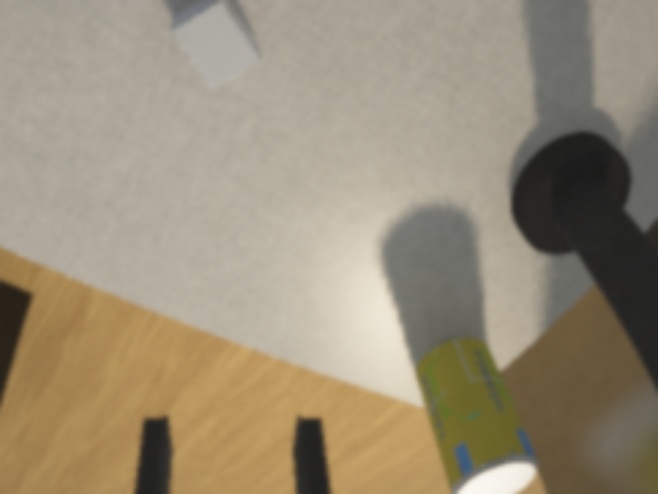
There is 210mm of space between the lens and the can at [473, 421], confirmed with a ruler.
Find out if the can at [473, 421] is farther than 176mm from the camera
Yes.

